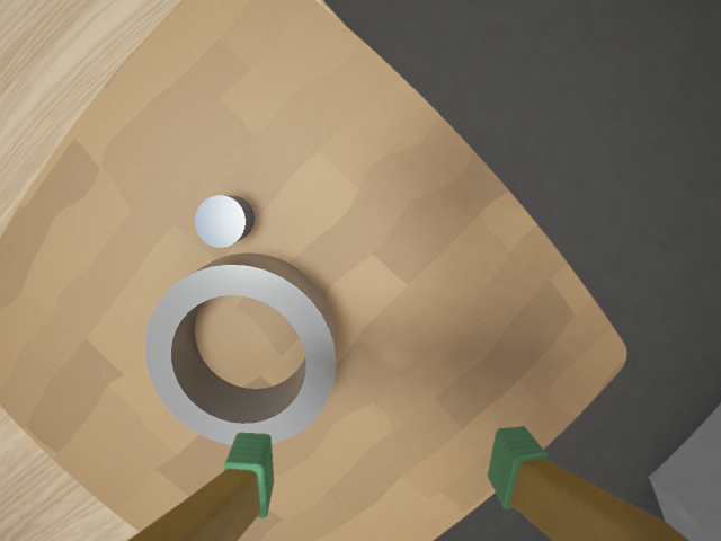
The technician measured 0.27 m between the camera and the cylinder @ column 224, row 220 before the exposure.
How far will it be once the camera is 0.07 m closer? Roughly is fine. It works out to 0.2 m.
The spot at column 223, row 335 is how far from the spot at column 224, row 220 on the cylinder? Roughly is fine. Straight line: 0.1 m.
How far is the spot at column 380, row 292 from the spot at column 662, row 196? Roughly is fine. It comes to 1.47 m.
